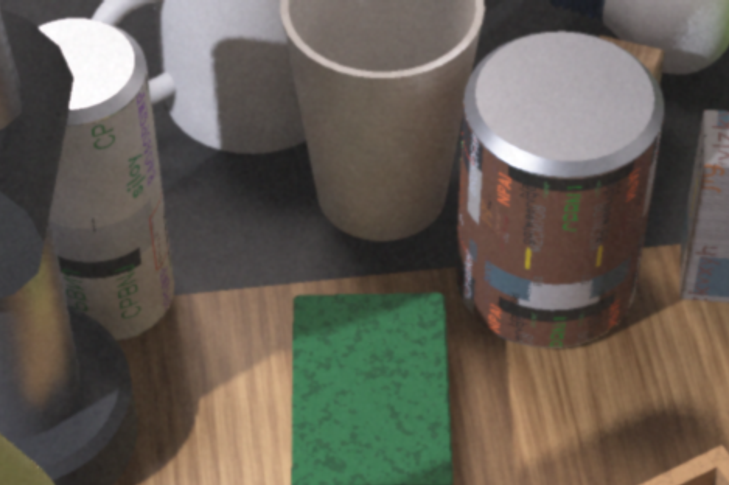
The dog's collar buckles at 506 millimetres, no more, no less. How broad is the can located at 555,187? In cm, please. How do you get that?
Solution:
Distance ≈ 78.4 cm
Endpoints: (461, 185), (650, 195)
Span in pixels = √((650 - 461)² + (195 - 185)²) = 189 px
Focal length ≈ 2080 px
Actual span = distance · span in pixels / focal length = 78.4 · 189 / 2080 = 7.1 cm
